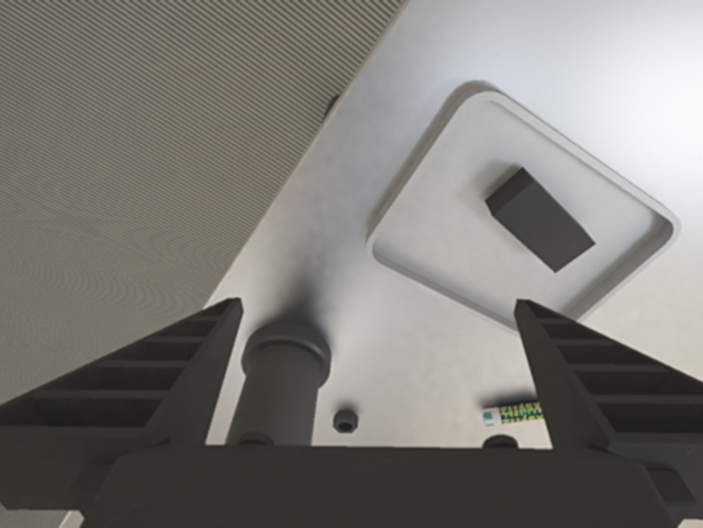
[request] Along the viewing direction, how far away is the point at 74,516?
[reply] 0.66 meters
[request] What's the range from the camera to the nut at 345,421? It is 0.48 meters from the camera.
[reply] 0.48 meters
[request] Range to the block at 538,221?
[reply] 0.31 meters
